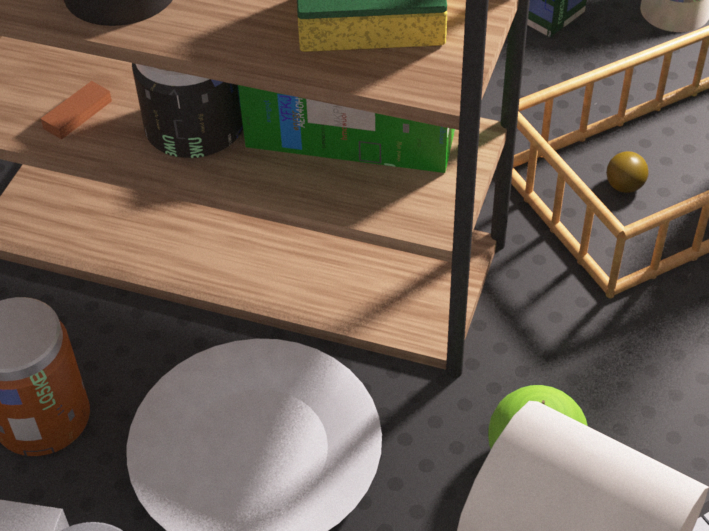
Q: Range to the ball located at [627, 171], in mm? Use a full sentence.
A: The range from the camera to the ball located at [627, 171] is 1216 mm.
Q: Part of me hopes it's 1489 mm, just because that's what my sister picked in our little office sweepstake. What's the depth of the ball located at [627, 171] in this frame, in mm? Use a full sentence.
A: The distance from the camera to the ball located at [627, 171] is 1216 mm.
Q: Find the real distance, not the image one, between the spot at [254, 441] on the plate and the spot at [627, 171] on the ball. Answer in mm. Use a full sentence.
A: The spot at [254, 441] on the plate and the spot at [627, 171] on the ball are 442 mm apart.
